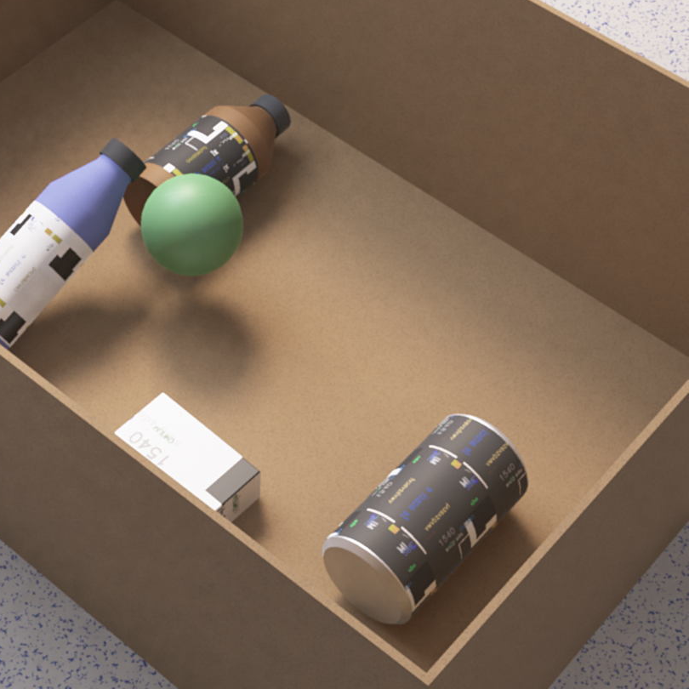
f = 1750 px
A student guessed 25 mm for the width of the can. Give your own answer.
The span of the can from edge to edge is 65 mm.
